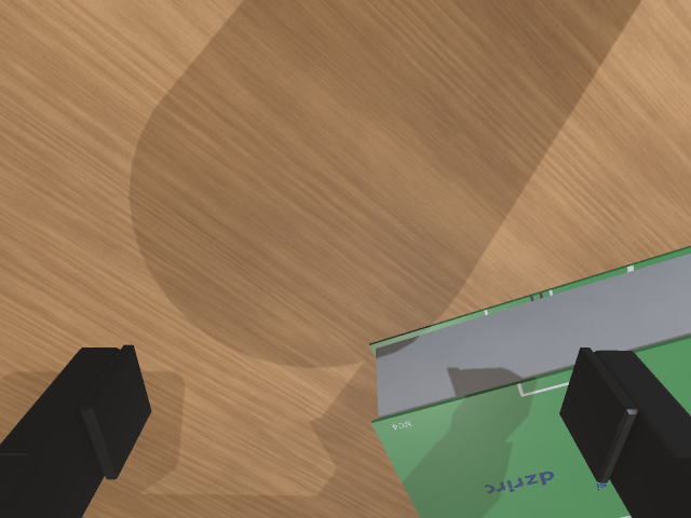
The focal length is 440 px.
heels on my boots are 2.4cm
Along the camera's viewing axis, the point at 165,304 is 14.8cm out.
